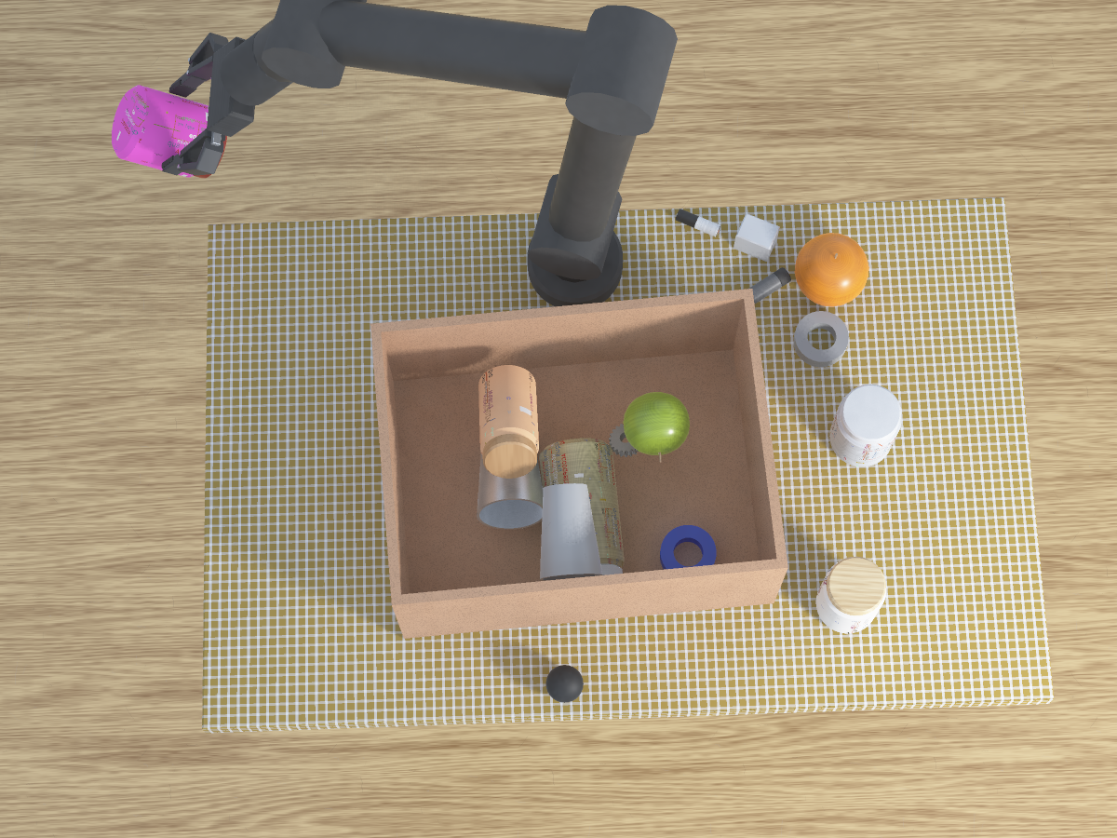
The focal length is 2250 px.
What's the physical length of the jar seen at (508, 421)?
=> 12 cm
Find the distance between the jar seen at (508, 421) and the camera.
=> 233 cm
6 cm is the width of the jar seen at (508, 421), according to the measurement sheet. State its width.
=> 6 cm
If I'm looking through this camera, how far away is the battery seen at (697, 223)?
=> 253 cm
